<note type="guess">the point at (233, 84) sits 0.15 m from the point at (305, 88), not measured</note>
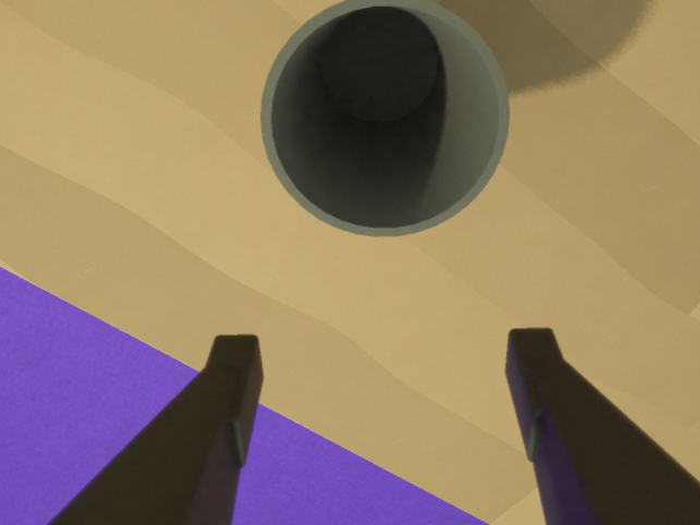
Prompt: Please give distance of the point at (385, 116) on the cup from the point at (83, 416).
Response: 1.2 m

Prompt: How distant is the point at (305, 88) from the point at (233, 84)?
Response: 0.046 m

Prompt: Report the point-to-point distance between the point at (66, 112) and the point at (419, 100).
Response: 0.138 m

